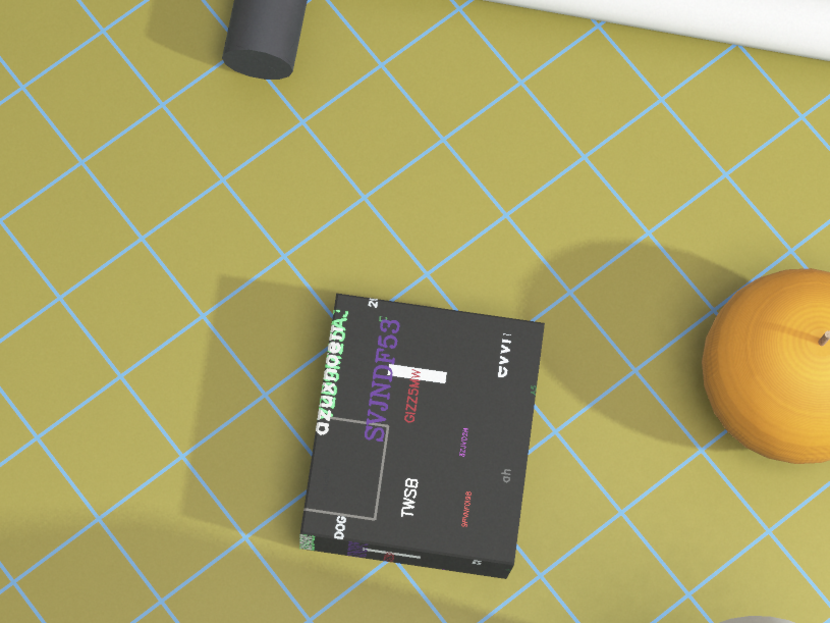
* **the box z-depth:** 79 centimeters
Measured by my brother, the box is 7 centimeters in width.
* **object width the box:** 7 centimeters
